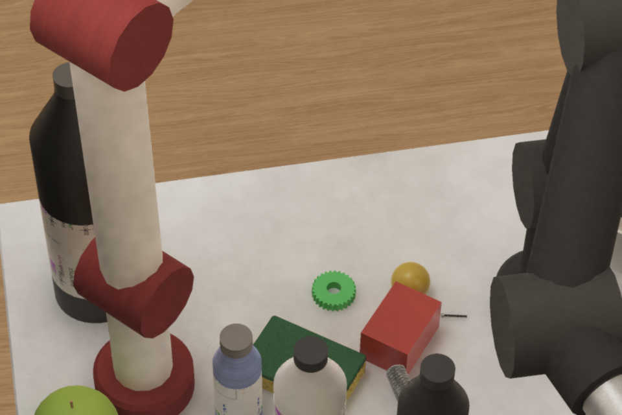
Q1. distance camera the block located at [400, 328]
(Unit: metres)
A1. 1.72 metres or so.

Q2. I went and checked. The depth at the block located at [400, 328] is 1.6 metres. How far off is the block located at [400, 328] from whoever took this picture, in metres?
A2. The depth is 1.6 metres.

